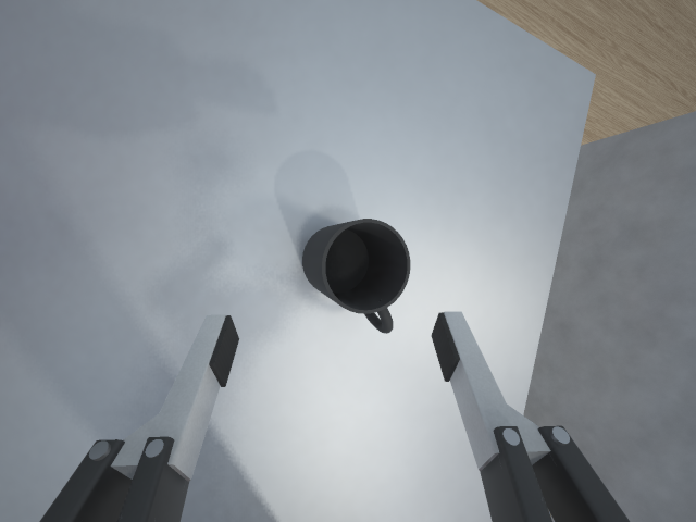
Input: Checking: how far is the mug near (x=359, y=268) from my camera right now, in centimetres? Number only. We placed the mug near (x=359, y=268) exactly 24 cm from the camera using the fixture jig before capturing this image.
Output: 24
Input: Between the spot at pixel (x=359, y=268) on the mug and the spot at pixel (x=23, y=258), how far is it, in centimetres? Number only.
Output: 21.3
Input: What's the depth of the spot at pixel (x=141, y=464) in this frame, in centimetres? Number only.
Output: 5.8
